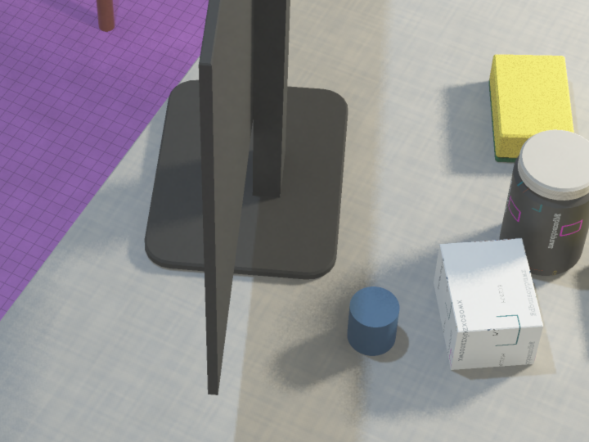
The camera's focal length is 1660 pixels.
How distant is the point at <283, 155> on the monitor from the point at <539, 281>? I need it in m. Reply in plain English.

Measured point to point, the point at <283, 155> on the monitor and the point at <539, 281> are 0.25 m apart.

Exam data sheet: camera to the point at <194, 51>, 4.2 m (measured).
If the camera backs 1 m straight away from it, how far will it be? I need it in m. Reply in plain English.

That would be 5.2 m.

